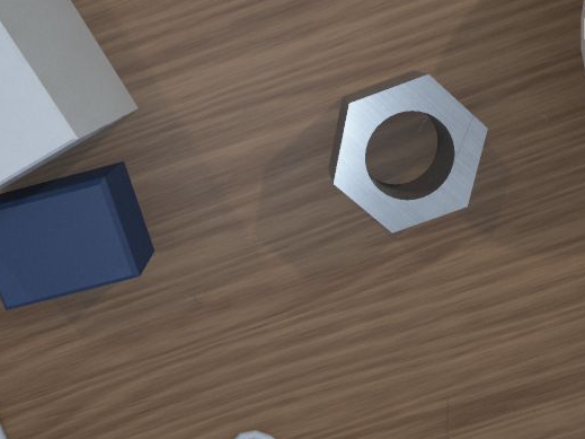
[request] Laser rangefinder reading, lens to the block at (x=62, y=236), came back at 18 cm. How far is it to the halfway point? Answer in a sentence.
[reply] Going by the figure you gave, it's 9 cm.
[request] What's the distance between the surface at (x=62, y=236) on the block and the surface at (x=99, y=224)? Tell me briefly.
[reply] 1.1 cm
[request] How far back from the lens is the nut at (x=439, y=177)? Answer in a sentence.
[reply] It's 18.9 cm away.
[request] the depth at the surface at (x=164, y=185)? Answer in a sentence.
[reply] It's 20.3 cm away.
